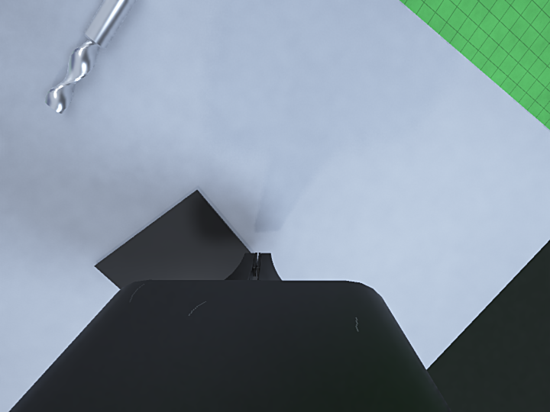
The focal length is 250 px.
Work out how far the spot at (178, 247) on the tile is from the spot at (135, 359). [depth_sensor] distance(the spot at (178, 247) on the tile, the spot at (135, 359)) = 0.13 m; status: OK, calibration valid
0.13 m
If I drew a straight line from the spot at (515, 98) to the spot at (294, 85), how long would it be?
1.196 m
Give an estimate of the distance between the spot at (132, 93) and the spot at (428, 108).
0.208 m
